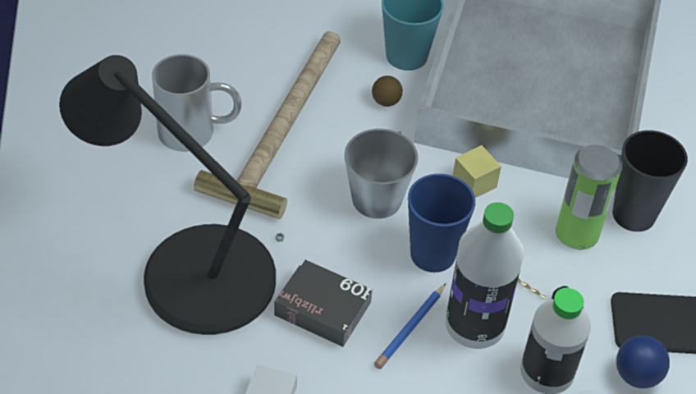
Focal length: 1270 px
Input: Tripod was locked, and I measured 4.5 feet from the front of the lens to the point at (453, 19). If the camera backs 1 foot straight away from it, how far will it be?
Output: 5.5 feet
